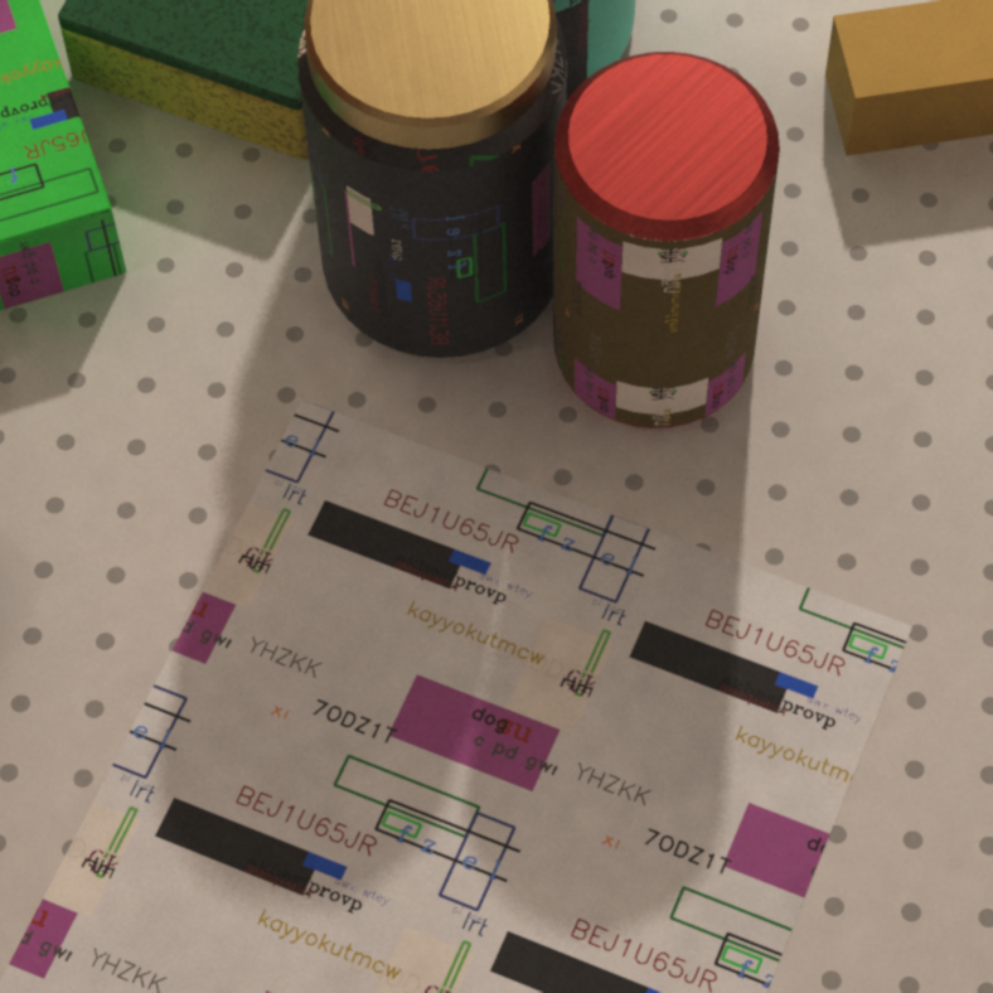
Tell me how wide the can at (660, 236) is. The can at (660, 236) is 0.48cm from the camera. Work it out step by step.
0.48cm can't be right, so I'll go by the picture.
Depth ~ 89.3 cm
Edges: (555, 238), (768, 241)
Span in pixels = sqrt((768 - 555)**2 + (241 - 238)**2) = 213 px
Focal length ~ 3000 px
Real span = depth * span in pixels / focal length = 89.3 * 213 / 3000 = 6.3 cm
